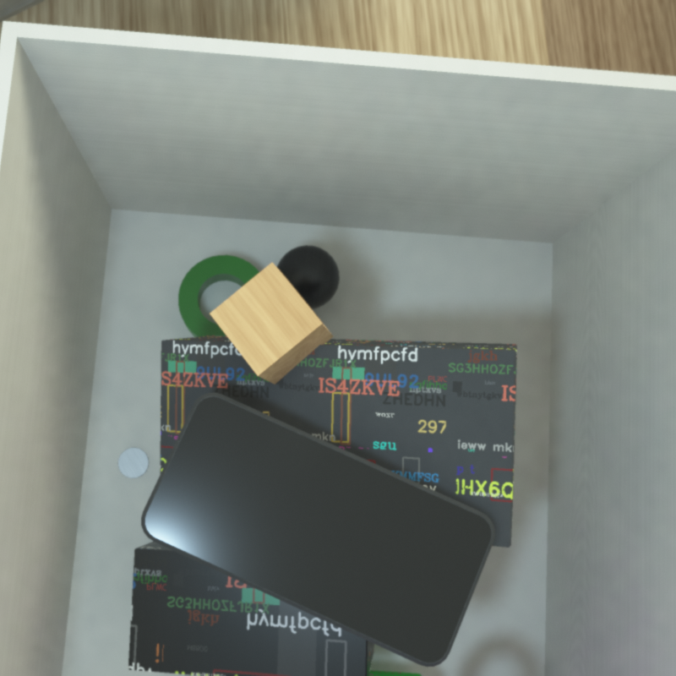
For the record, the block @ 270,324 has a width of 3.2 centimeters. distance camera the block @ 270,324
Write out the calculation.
Real size = 3.2 cm (from the question)
Edge pixels: (239, 351), (302, 299)
Size in pixels = √((302 − 239)² + (351 − 299)²) = 82 px
Focal length ≈ 840 px
Distance = focal length × real size / size in pixels = 840 × 3.2 / 82 = 32.8 cm
